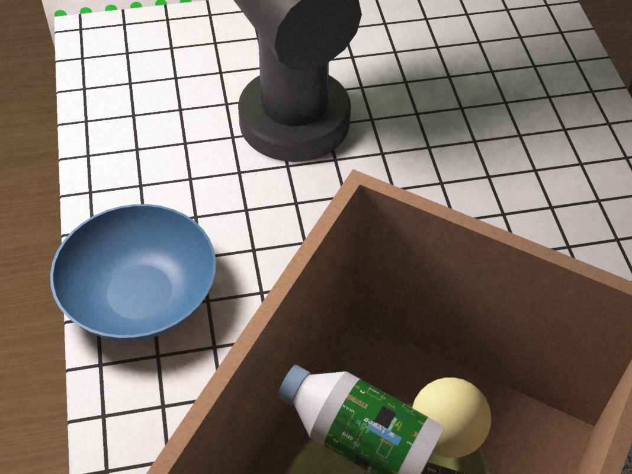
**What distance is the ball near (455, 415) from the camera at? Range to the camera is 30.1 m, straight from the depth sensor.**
30.1 m can't be right. It looks like about 30.1 inches.

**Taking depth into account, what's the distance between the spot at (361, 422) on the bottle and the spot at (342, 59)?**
26.3 inches

